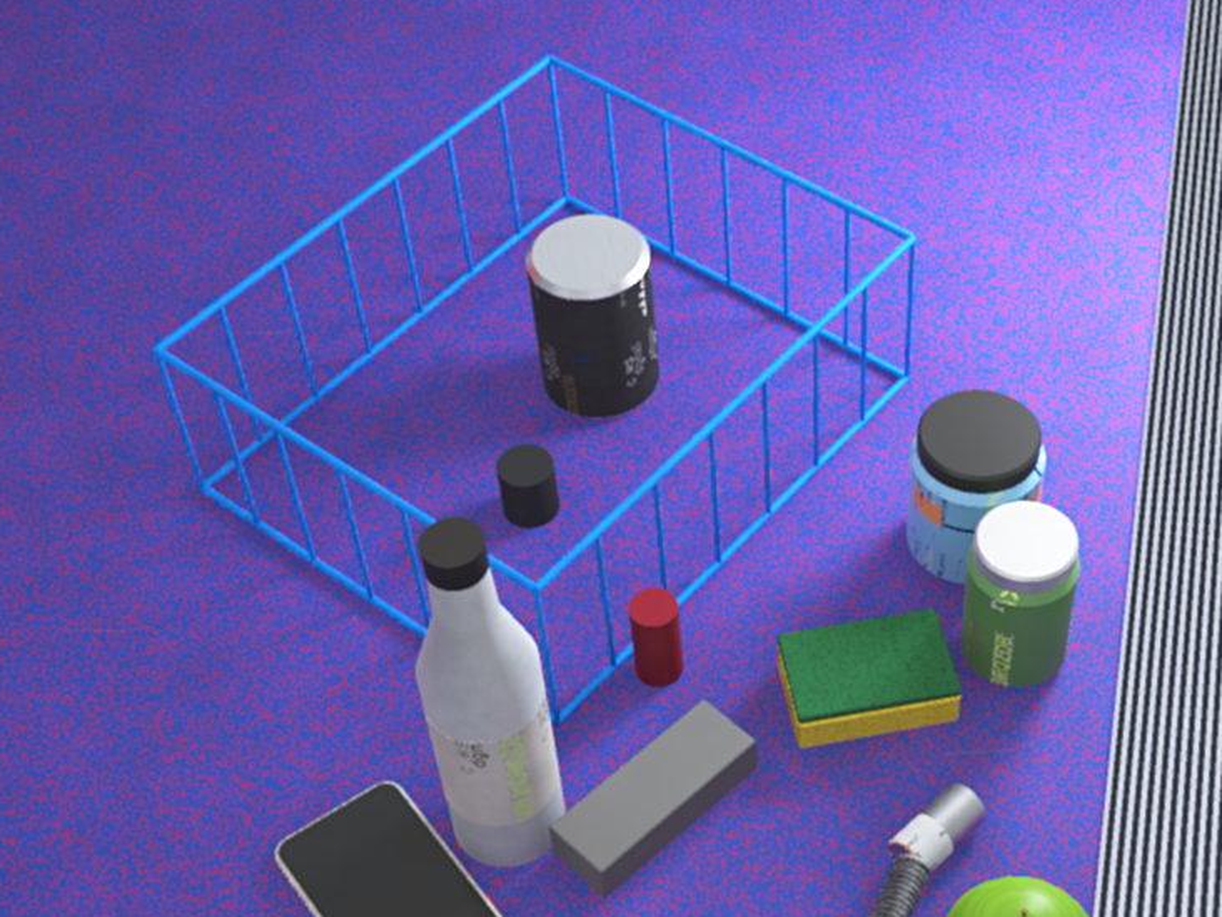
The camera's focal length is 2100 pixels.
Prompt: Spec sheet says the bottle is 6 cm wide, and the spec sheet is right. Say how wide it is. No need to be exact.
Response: 6 cm.

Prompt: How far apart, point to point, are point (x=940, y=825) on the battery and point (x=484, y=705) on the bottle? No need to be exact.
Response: 26 cm.

